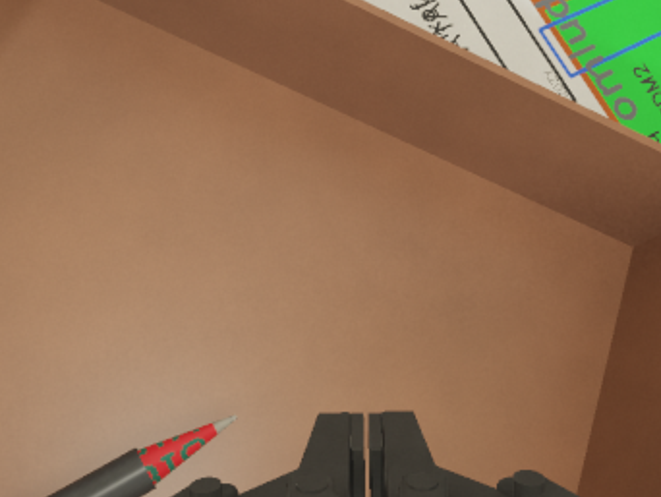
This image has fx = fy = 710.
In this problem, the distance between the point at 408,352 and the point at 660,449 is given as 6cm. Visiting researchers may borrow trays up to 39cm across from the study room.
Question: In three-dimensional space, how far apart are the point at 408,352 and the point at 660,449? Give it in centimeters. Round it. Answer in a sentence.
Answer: It comes to 6cm.

